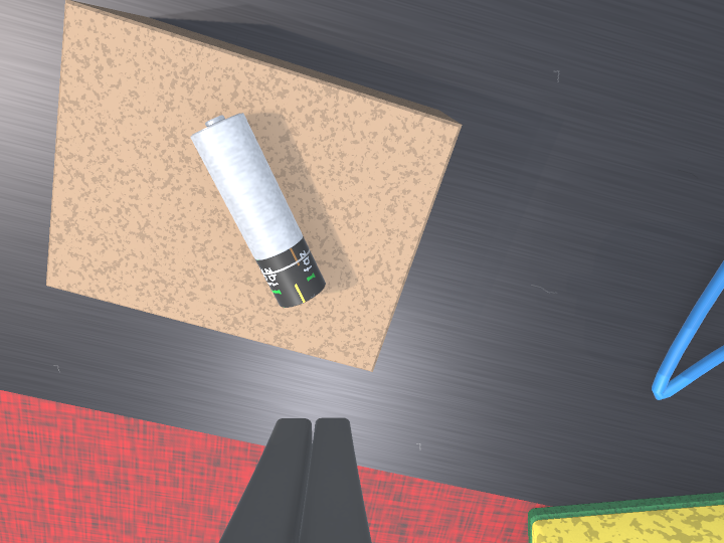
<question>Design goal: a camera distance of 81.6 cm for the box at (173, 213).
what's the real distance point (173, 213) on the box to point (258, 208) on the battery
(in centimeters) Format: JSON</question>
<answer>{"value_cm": 3.1}</answer>
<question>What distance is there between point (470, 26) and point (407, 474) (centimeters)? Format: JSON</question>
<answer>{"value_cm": 19}</answer>
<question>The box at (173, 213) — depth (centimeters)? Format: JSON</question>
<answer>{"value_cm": 14.1}</answer>
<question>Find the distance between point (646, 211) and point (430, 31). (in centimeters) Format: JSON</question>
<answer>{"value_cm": 10.3}</answer>
